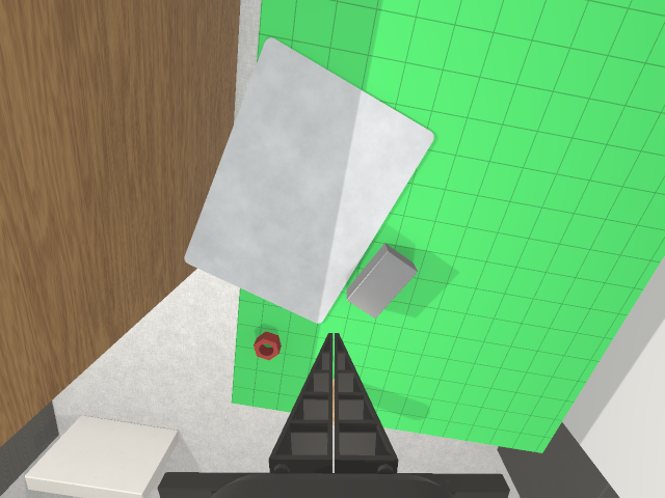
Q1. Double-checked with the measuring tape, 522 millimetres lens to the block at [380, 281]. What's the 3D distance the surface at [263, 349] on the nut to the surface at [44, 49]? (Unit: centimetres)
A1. 64.1

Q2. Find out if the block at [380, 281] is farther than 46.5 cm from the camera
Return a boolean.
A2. true

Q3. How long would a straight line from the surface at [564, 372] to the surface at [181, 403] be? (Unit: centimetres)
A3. 218.4

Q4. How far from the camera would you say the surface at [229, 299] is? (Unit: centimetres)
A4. 172.2

